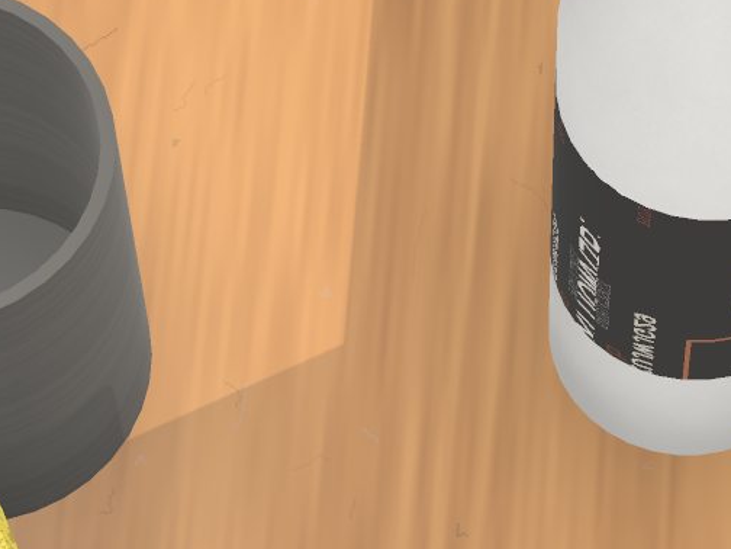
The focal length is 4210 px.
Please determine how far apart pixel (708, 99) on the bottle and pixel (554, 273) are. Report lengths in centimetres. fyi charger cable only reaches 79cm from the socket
Roughly 11.5 cm in a straight line.
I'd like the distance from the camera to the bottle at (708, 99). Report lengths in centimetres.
Approximately 77.6 cm.
